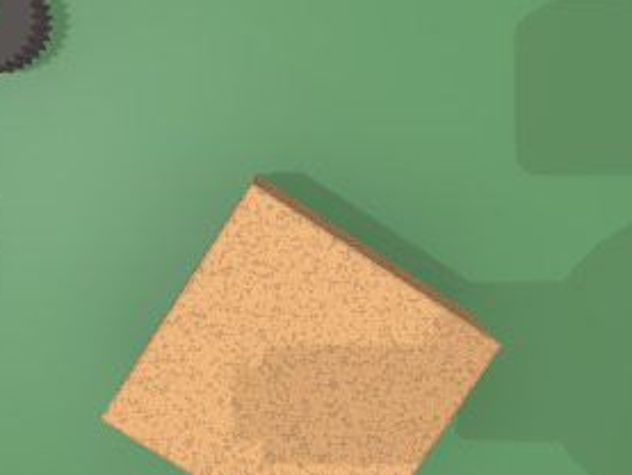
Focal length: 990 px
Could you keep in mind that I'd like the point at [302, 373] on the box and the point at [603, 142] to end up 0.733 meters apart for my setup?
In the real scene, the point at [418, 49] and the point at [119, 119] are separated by 0.082 meters, point to point.
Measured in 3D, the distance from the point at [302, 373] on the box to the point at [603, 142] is 0.107 meters.
